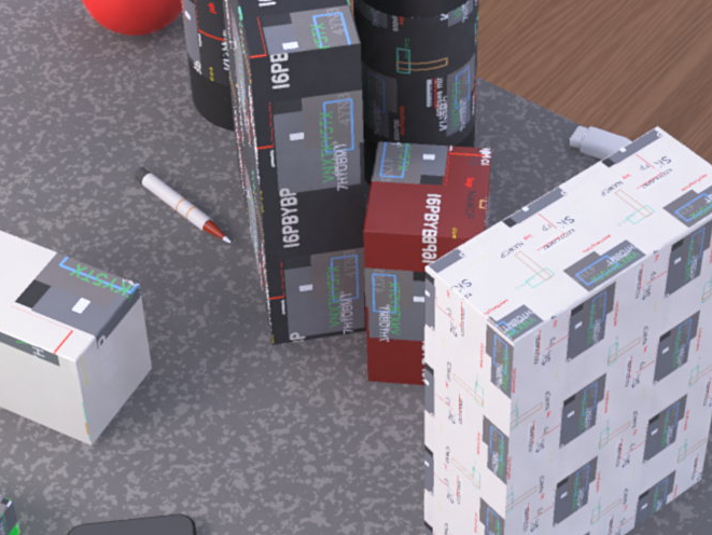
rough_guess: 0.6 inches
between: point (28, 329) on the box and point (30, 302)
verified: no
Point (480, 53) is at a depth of 98.7 inches.
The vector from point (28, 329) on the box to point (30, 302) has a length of 0.8 inches.
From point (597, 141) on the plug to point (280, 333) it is 10.2 inches.
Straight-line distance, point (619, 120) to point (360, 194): 54.6 inches.
